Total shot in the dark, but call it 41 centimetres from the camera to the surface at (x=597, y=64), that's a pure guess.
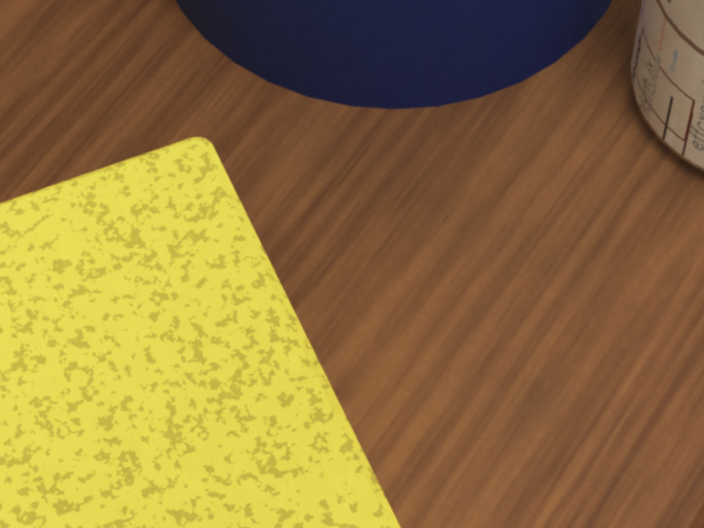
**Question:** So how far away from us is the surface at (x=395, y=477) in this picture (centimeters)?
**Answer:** Estimated at 37.9 centimetres.

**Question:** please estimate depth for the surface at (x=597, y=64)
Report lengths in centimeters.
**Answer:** 43 centimetres or so.

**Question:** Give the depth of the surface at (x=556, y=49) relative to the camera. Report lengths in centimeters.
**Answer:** Roughly 42.6 centimetres from the viewpoint.

